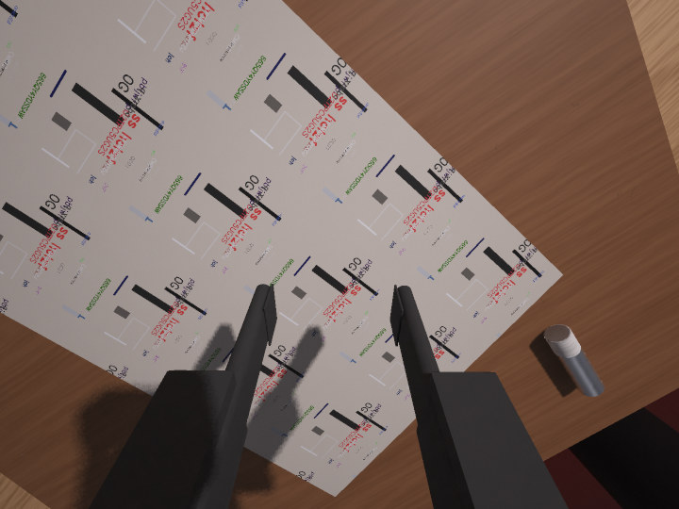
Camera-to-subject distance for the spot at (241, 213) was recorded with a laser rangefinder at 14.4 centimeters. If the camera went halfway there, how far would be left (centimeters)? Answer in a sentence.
It works out to 7.2 centimeters.
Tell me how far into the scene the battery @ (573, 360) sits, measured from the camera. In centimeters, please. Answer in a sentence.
That's 16.5 centimeters.
